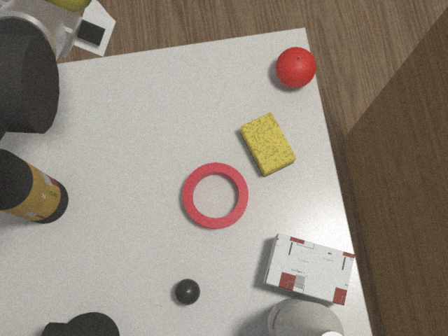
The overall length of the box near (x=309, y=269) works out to 12 cm.
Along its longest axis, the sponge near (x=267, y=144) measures 9.3 cm.
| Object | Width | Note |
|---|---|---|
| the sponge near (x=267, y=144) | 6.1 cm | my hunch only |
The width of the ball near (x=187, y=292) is 3.8 cm.
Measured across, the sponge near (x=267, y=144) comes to 6.2 cm.
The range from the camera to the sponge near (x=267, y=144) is 79 cm.
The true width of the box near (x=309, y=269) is 7.7 cm.
